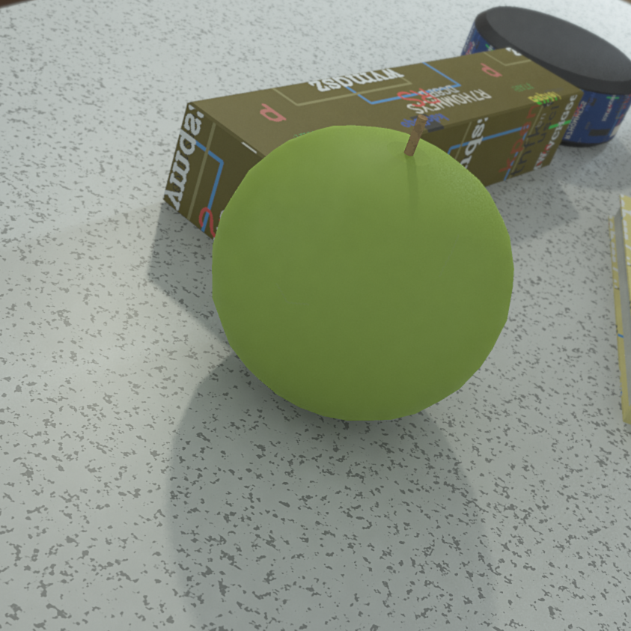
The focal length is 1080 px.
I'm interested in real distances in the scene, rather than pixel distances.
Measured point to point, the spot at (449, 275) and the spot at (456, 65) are 207mm apart.
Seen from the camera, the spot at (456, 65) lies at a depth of 436mm.
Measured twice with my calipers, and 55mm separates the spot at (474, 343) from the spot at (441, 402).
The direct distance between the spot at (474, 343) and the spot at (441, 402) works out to 55mm.
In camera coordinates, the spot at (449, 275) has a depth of 254mm.
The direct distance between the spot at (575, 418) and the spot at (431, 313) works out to 99mm.
